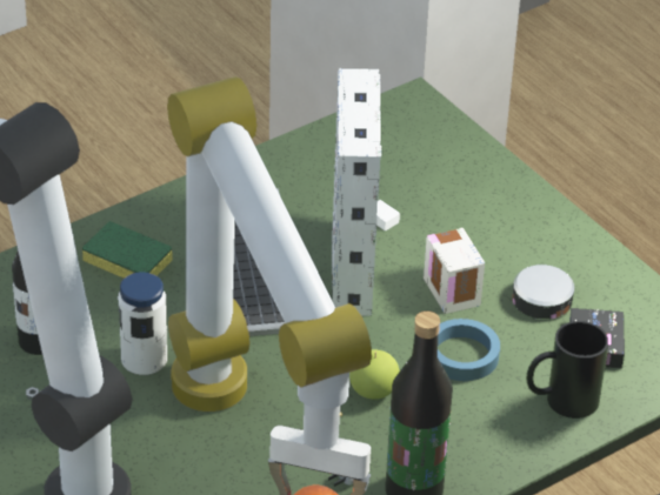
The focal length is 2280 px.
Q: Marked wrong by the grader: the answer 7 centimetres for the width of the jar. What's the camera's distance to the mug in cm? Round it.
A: 300 centimetres
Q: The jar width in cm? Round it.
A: 6 centimetres
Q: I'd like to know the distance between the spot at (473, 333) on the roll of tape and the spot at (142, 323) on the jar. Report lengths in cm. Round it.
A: 47 centimetres
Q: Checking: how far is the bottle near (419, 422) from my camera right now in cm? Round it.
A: 283 centimetres
